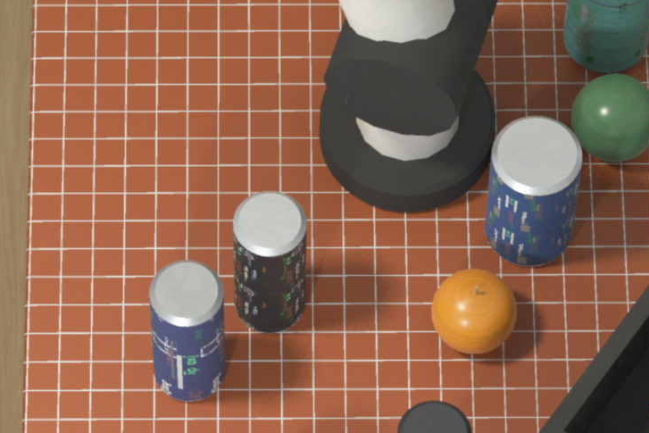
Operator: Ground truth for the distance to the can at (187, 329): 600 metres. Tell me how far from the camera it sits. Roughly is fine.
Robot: 600 metres can't be right. It looks like about 3 metres.
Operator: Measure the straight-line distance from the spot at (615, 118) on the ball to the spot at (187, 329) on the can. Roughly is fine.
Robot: ~0.4 metres.
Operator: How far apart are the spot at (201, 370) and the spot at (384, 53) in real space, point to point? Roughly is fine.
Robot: ~0.3 metres.
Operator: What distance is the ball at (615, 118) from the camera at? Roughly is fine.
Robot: ~3.2 metres.
